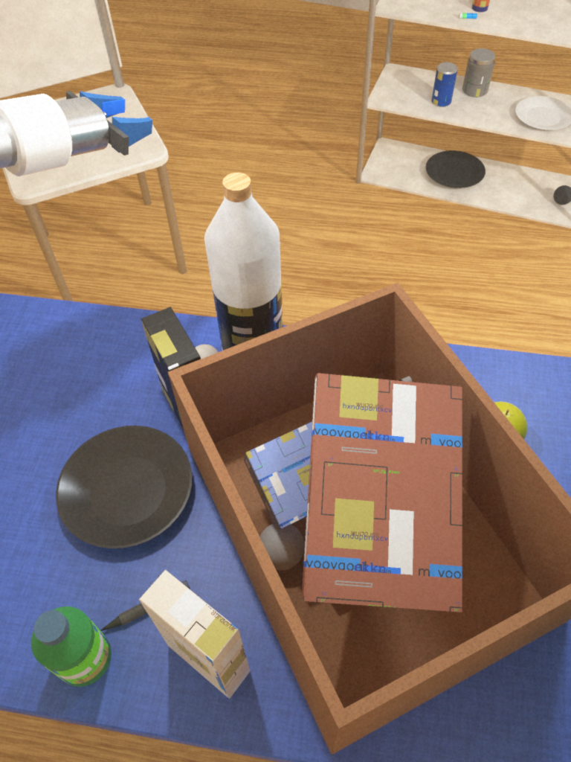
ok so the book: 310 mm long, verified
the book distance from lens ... 935 mm.
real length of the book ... 310 mm.
